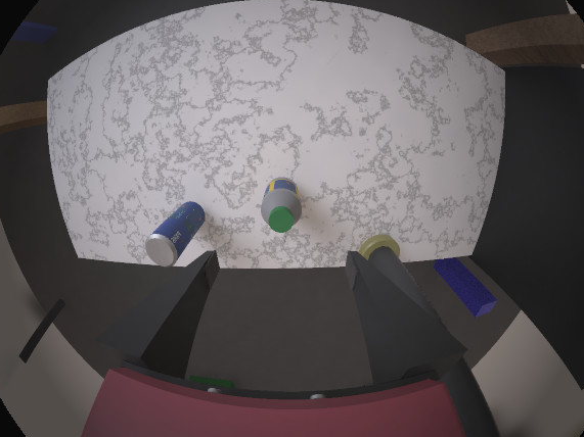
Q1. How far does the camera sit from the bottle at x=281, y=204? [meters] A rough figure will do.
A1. 0.27m.

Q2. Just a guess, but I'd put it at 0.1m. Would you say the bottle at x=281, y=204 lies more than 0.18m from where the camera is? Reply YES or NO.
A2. YES.

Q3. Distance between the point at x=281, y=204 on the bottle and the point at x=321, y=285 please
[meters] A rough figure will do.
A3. 1.31m.

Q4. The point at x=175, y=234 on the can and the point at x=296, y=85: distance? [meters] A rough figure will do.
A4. 0.28m.

